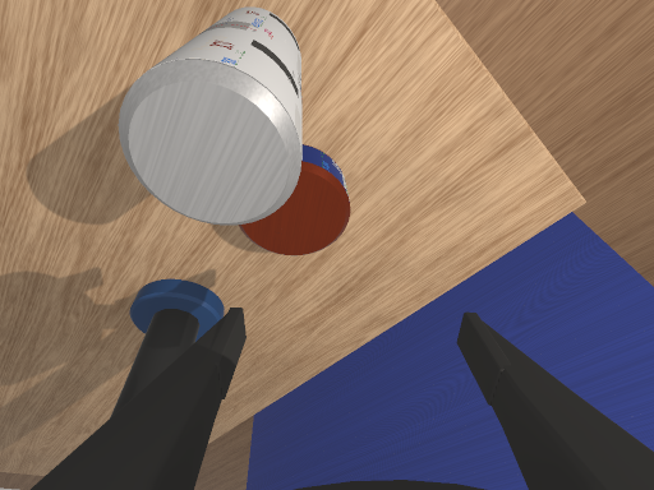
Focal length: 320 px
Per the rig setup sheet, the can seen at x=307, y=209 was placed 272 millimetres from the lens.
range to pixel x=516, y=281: 725 millimetres
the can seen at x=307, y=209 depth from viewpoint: 272 millimetres
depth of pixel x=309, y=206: 270 millimetres
